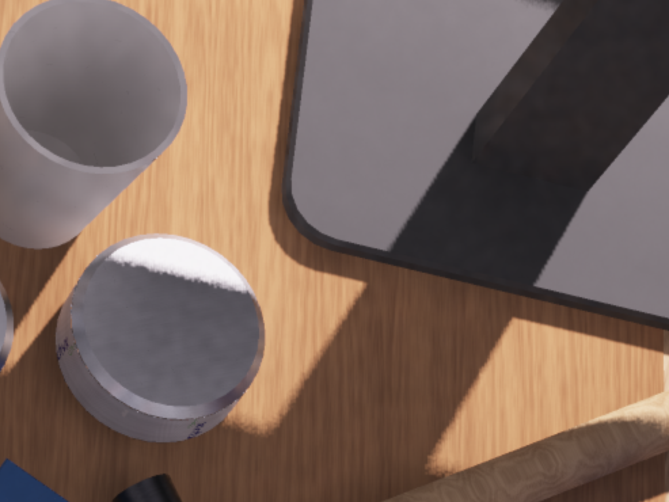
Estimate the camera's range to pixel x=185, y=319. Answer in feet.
6.4 ft
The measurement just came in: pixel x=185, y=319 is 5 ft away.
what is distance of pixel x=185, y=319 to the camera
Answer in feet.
5 ft
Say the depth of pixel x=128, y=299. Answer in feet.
5 ft
